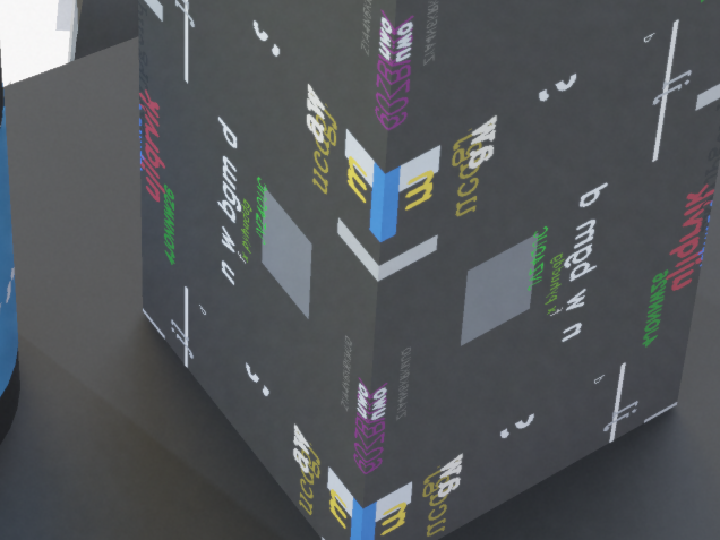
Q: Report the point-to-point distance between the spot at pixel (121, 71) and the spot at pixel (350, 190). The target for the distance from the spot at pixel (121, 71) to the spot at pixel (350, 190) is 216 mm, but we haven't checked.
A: It comes to 165 mm.
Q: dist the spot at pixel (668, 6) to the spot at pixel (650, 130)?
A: It comes to 33 mm.
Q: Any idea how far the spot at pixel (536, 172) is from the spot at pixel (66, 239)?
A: My estimate is 147 mm.
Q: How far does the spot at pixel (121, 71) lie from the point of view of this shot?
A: Around 826 mm.
